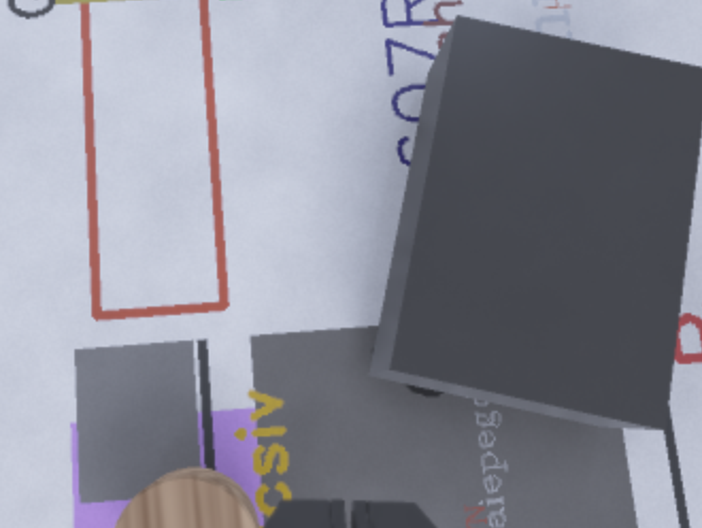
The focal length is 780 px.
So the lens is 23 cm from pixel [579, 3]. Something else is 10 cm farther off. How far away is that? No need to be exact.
33 cm
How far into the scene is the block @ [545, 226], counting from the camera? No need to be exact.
about 18 cm
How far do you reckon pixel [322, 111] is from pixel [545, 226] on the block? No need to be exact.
about 7 cm
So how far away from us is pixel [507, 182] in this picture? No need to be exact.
about 18 cm
